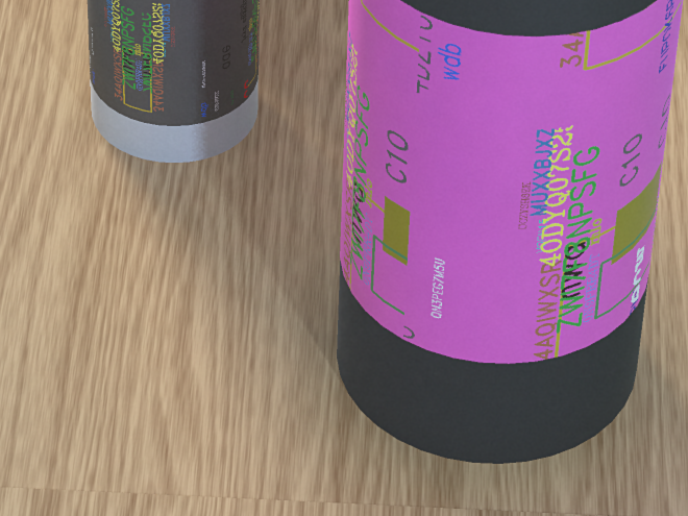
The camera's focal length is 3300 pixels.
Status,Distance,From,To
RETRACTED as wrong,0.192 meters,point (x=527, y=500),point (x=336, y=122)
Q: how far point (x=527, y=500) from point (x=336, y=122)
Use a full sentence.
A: Measured in 3D, the distance from point (x=527, y=500) to point (x=336, y=122) is 0.17 meters.
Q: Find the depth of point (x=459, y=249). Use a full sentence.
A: The camera is separated from point (x=459, y=249) by 0.88 meters.
